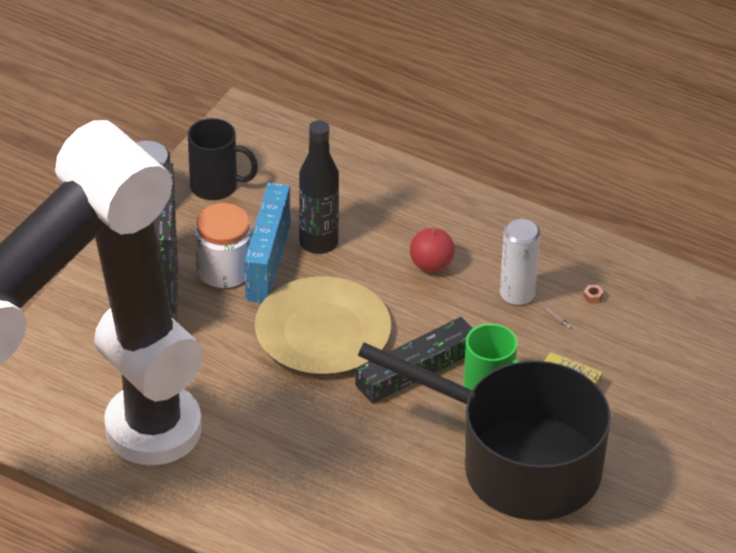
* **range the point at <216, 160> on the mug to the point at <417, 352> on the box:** 47 centimeters
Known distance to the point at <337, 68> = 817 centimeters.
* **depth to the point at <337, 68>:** 817 centimeters
